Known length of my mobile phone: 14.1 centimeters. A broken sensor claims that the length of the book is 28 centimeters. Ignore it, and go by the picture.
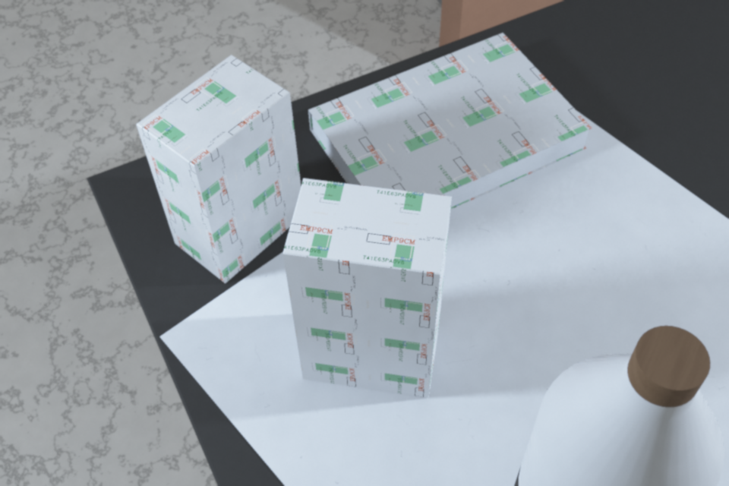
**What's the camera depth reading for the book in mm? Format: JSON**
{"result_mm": 826}

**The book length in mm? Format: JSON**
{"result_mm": 221}

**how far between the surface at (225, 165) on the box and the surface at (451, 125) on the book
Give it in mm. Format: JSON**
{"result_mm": 248}

